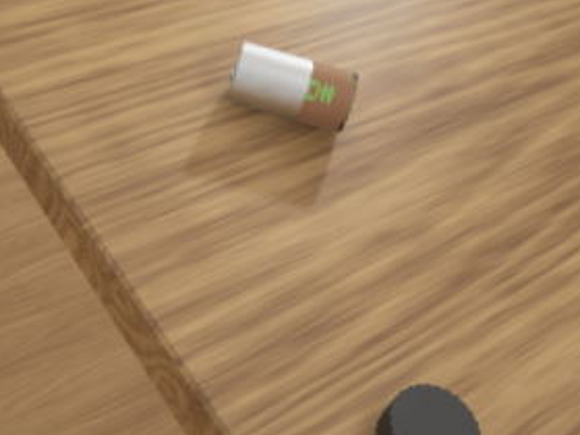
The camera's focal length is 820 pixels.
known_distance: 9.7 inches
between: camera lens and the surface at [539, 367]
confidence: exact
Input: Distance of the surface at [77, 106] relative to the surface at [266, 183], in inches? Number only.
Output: 2.6
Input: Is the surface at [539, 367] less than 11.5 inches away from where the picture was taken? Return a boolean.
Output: True
